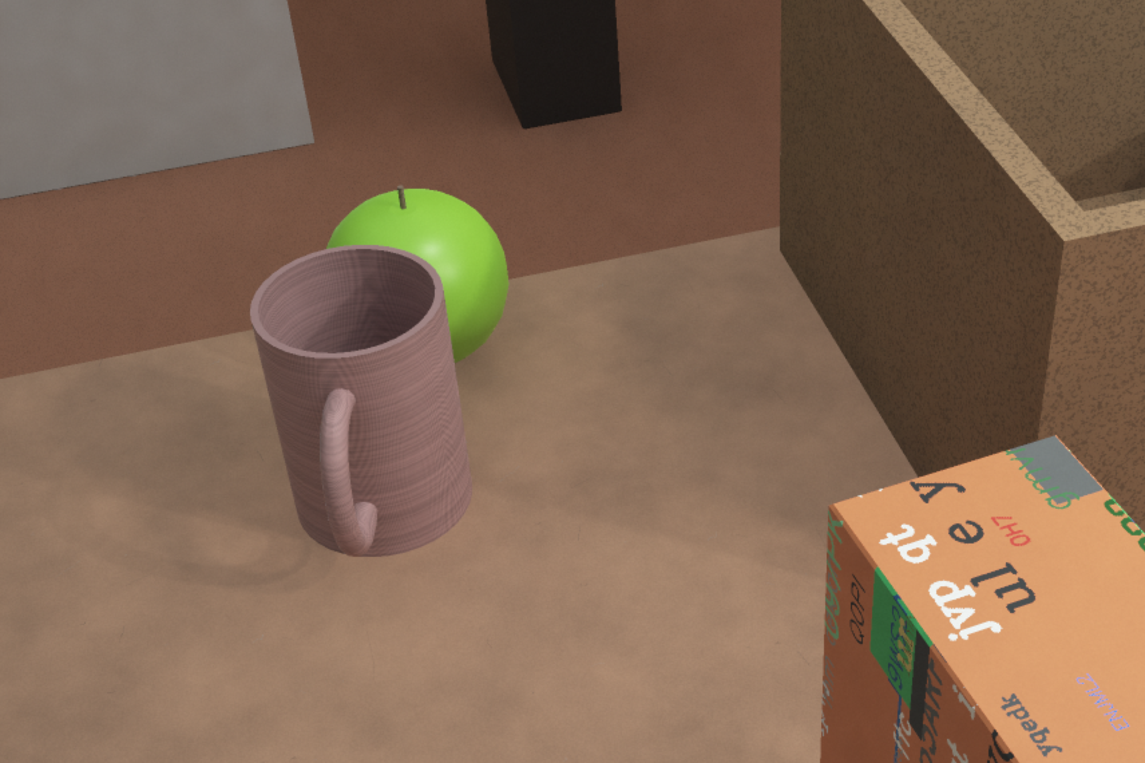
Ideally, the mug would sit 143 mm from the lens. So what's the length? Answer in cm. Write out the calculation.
Depth ≈ 68.1 cm
Edge pixels: (334, 248), (405, 552)
Span in the image = √((405 - 334)² + (552 - 248)²) = 312 px
Focal length ≈ 1760 px
Actual span = depth · span in the image / focal length = 68.1 · 312 / 1760 = 12.1 cm
